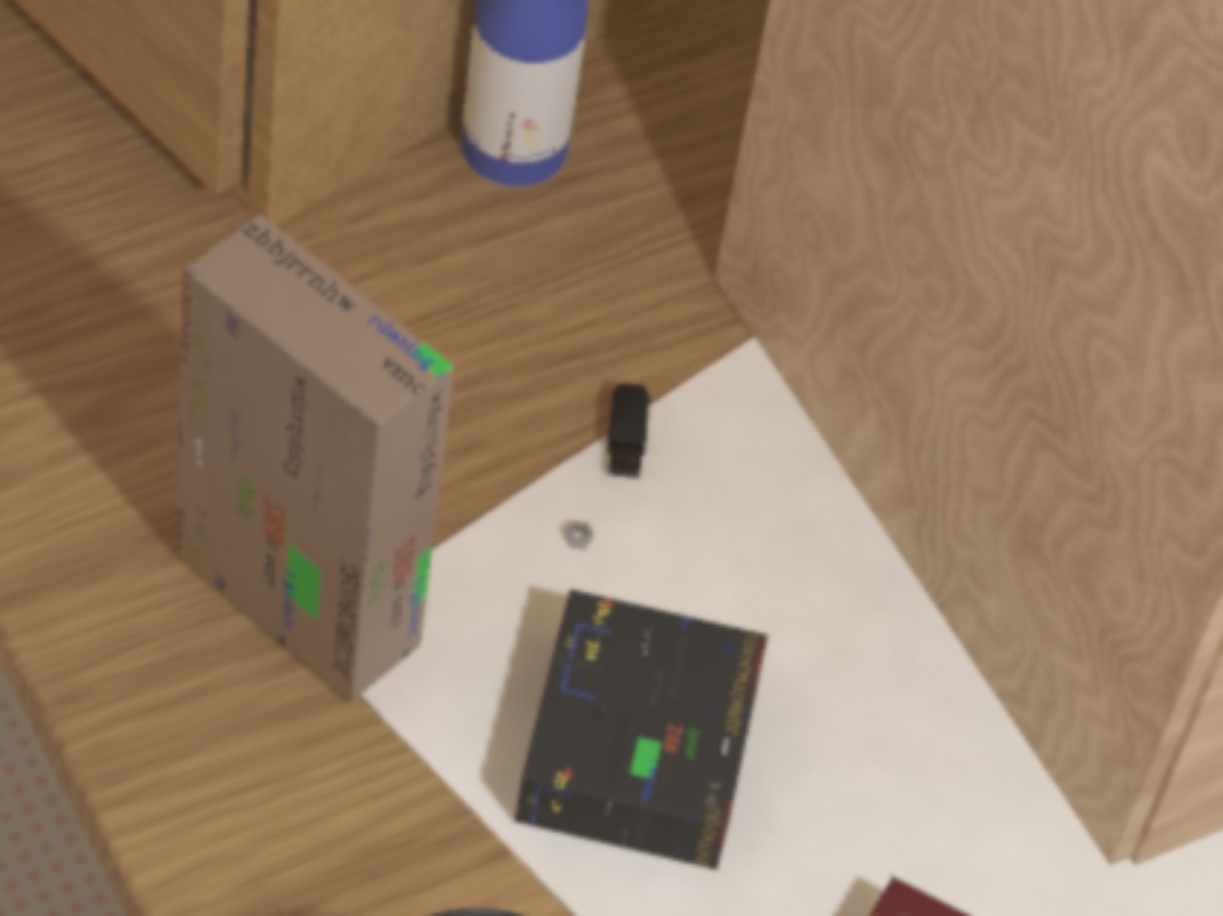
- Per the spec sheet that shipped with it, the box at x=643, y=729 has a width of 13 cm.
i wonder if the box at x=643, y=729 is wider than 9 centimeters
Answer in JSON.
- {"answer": true}
